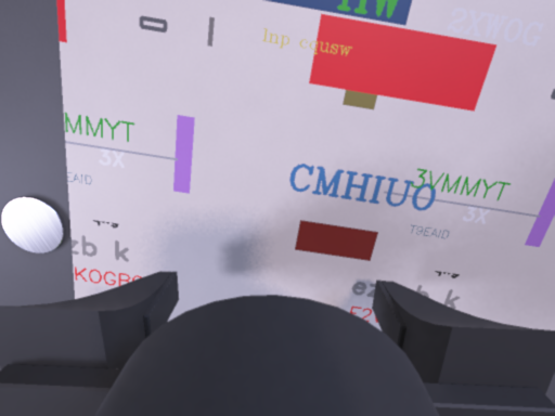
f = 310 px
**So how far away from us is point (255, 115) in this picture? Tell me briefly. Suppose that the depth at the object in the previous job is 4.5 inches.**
Around 4.3 inches.

